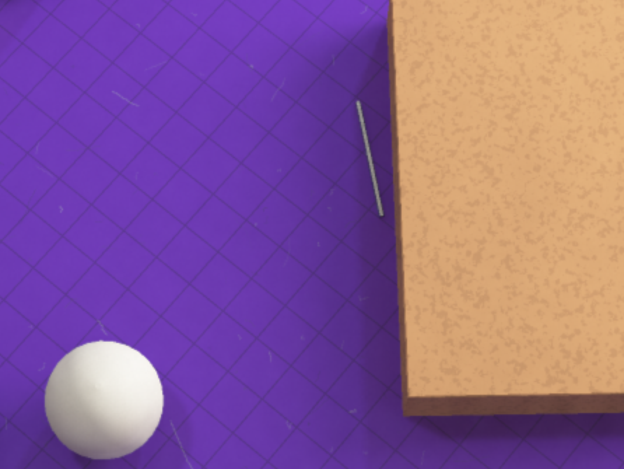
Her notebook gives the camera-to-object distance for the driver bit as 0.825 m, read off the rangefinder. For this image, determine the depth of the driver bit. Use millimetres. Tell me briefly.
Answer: You said it's 825 mm.
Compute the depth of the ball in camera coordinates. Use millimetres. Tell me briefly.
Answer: The camera is 744 mm from the ball.
